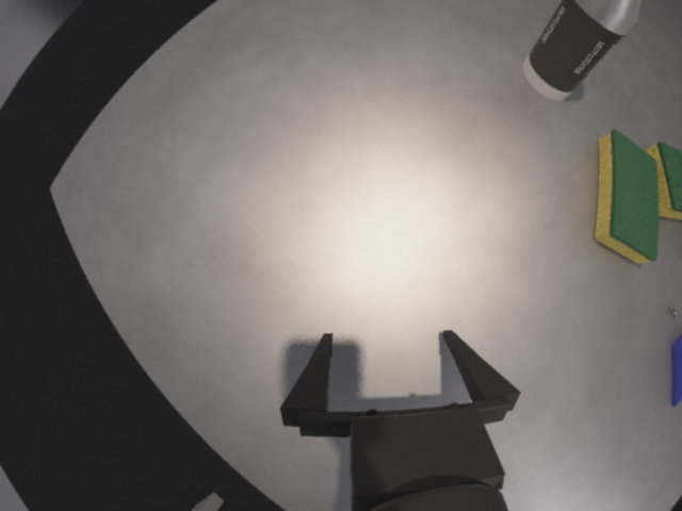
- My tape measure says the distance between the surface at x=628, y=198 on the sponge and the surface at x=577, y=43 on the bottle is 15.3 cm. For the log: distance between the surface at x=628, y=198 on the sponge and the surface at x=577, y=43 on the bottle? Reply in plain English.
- From what you told me, 15.3 cm.
